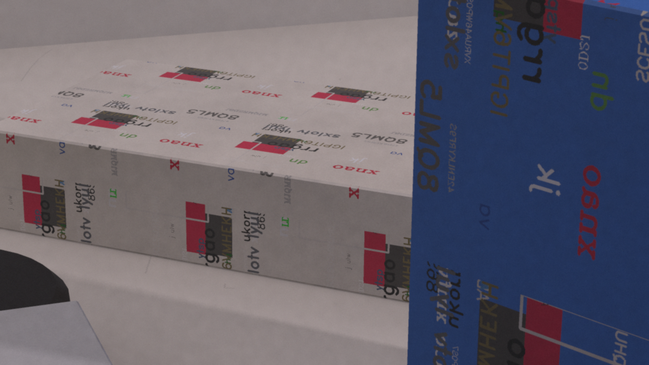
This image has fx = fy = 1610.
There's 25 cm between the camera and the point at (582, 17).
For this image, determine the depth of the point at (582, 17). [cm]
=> 25
